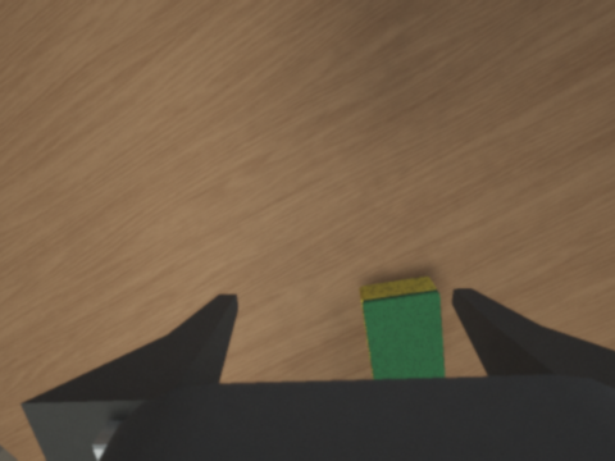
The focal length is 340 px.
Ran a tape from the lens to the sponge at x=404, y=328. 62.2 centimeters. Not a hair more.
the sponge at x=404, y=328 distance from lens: 62.2 centimeters
